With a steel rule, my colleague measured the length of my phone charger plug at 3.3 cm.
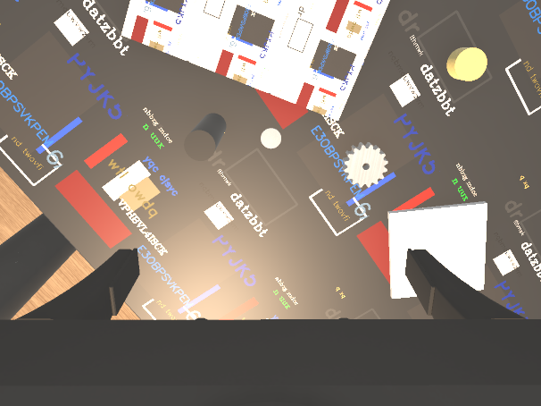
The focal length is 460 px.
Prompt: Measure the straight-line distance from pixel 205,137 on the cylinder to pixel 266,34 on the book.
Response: Approximately 11.1 cm.

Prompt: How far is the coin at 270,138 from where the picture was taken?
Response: Approximately 41.5 cm.

